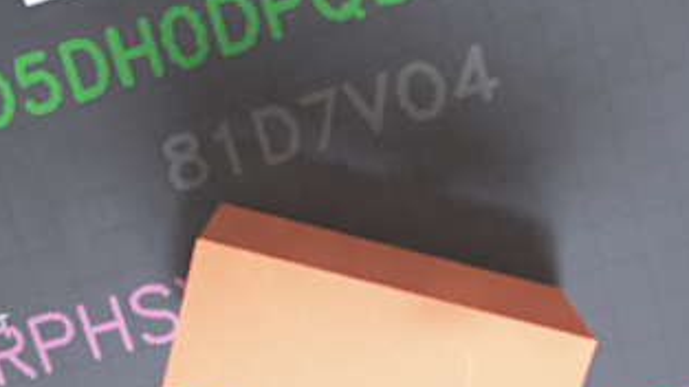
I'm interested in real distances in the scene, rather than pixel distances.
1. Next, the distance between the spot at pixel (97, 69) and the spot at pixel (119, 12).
12 millimeters.
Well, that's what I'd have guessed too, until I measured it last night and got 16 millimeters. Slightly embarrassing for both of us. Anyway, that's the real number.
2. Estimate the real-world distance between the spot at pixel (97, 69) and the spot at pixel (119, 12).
16 millimeters.
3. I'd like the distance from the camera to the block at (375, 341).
240 millimeters.
